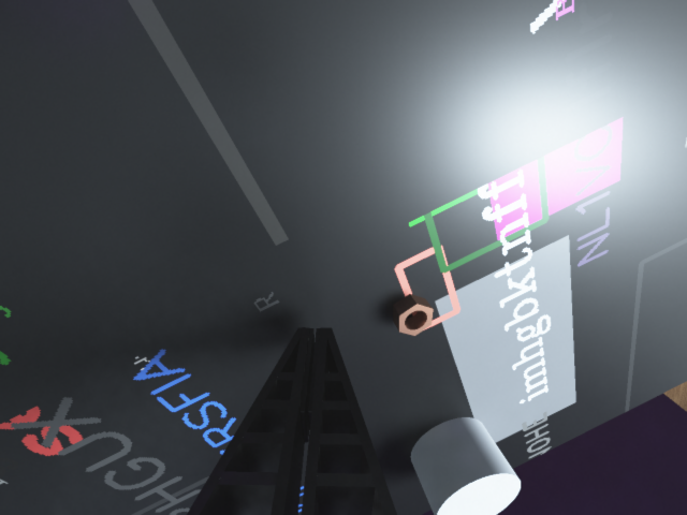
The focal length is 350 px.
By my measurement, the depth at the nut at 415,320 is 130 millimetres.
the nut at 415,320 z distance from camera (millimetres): 130
